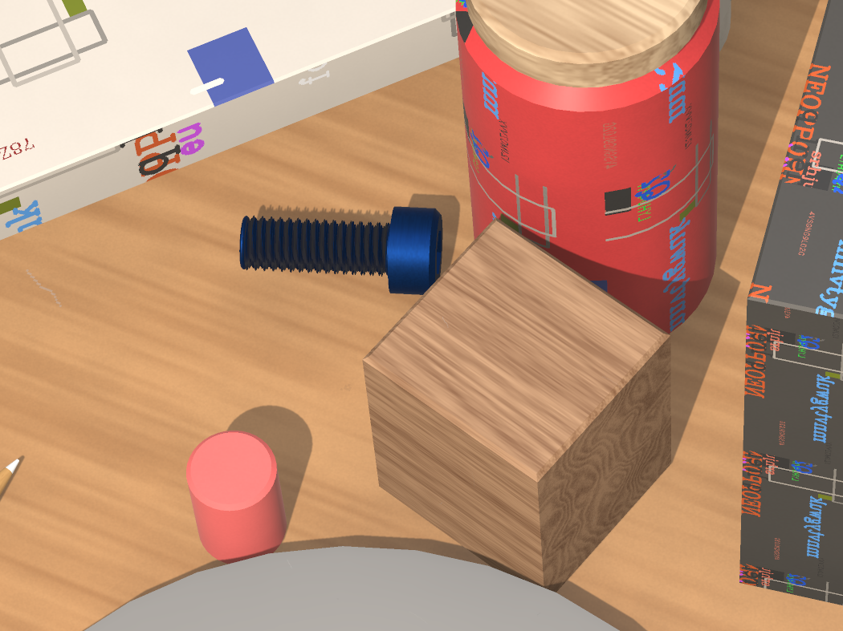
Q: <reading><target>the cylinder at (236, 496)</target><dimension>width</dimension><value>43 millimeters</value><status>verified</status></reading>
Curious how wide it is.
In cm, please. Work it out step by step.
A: True size = 4.3 cm (your figure)
There's nothing to calculate: the width is 4.3 cm.
